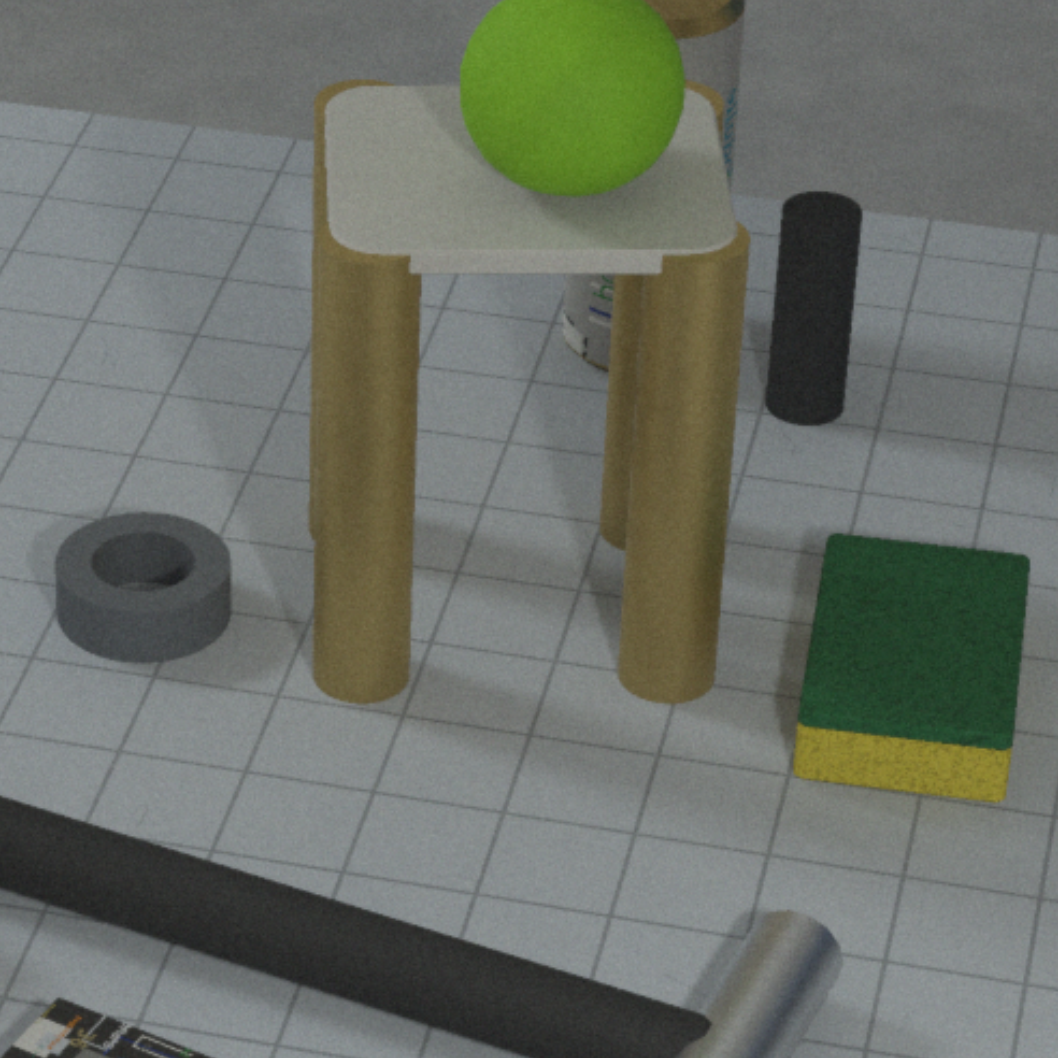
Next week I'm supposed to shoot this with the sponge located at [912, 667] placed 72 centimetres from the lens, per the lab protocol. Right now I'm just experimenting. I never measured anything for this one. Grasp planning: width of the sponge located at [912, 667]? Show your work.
Depth ≈ 126.5 cm
Edges: (809, 655), (1018, 679)
Size in the image = √((1018 - 809)² + (679 - 655)²) = 210 px
Focal length ≈ 4320 px
True size = depth · size in the image / focal length = 126.5 · 210 / 4320 = 6.1 cm
